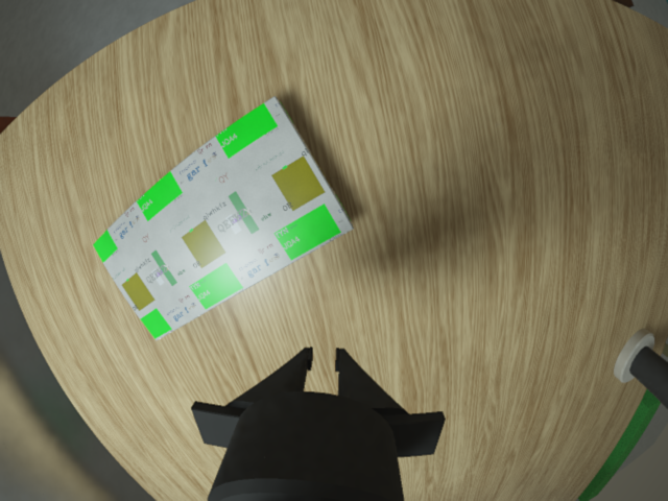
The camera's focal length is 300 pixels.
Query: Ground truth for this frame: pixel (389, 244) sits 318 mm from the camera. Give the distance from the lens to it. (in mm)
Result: The answer is 318 mm.
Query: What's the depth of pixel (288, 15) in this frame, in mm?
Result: The camera is 246 mm from pixel (288, 15).
